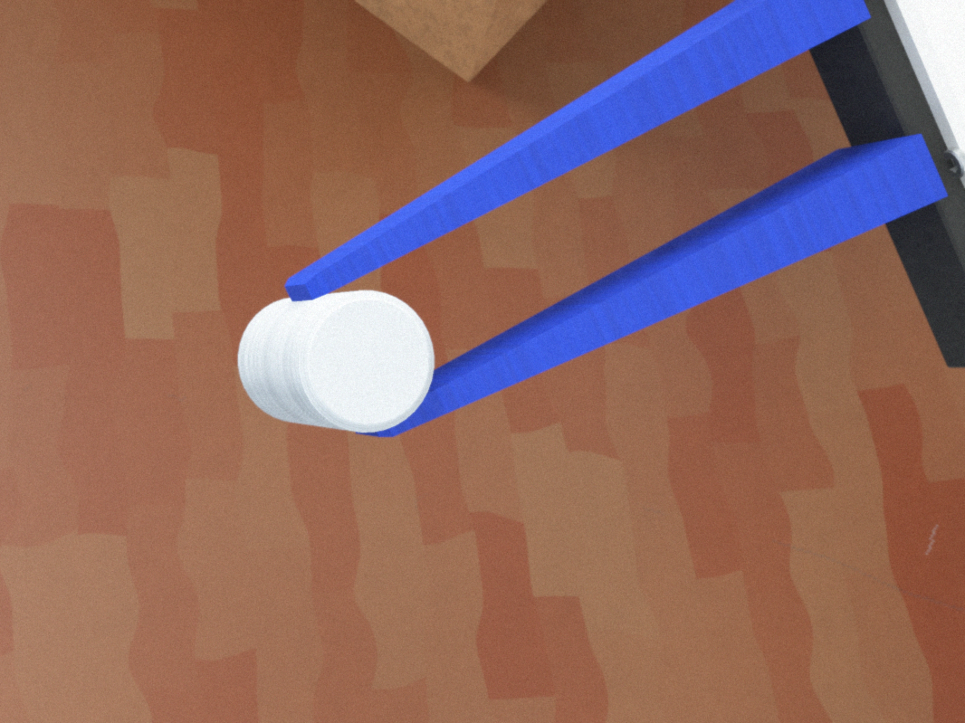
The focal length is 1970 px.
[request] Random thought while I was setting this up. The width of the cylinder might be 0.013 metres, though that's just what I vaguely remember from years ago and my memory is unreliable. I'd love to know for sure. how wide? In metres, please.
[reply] It's about 0.019 metres across.
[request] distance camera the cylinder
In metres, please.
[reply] The camera is 0.27 metres from the cylinder.
